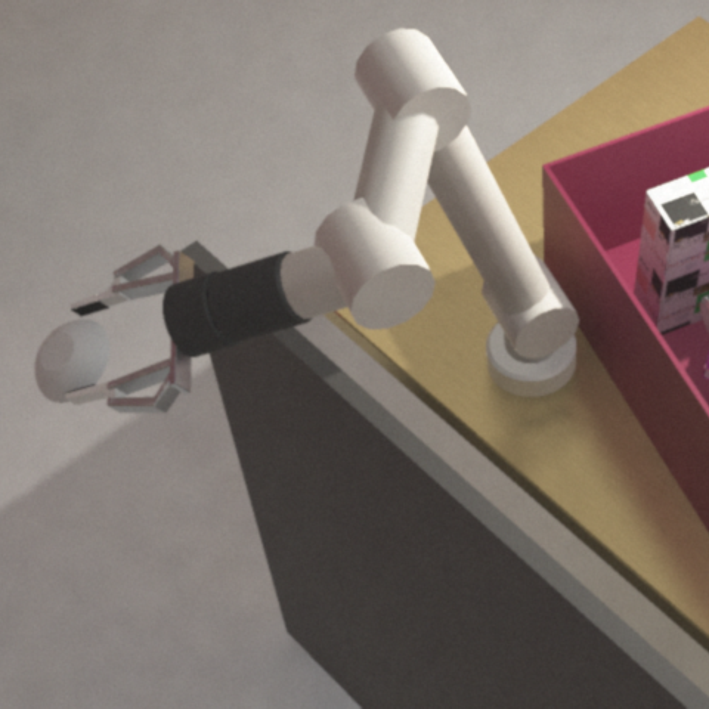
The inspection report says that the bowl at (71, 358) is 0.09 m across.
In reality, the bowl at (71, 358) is 0.09 m wide.
